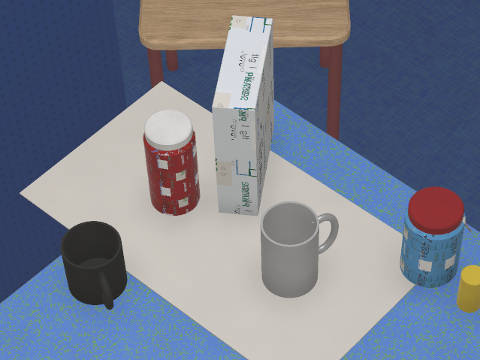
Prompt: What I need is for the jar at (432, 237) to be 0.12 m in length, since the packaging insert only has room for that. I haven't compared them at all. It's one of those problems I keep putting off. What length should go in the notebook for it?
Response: 0.14 m

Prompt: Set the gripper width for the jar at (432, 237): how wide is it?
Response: 0.08 m

